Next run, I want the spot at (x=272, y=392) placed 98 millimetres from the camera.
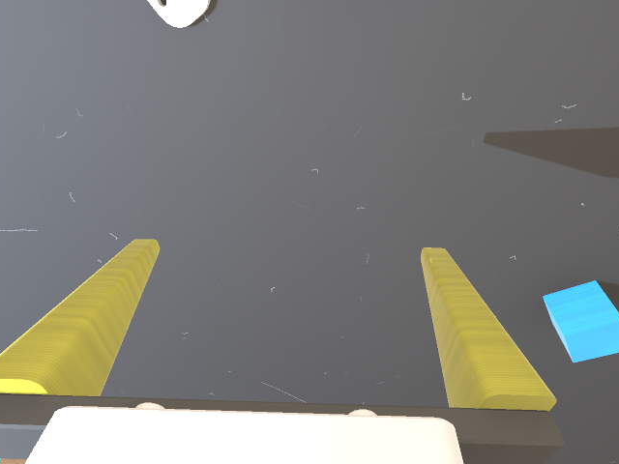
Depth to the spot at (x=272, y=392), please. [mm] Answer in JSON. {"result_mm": 373}
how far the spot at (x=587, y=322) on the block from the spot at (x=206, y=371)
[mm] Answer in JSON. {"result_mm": 313}
